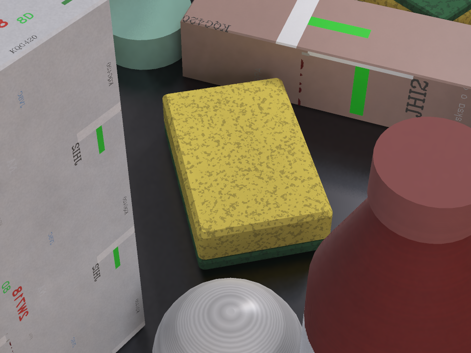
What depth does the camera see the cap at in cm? About 49 centimeters
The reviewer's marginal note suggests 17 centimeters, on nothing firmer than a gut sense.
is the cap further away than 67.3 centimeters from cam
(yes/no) No
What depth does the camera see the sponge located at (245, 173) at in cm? About 41.8 centimeters
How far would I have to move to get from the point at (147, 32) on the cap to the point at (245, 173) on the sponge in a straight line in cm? About 11.3 centimeters
